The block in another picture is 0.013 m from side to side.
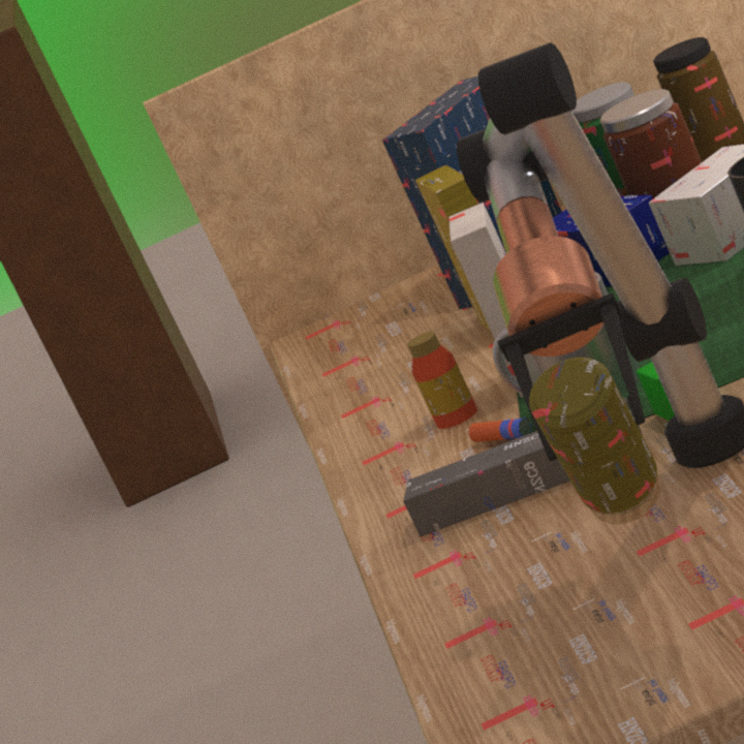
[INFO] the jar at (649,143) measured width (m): 0.09
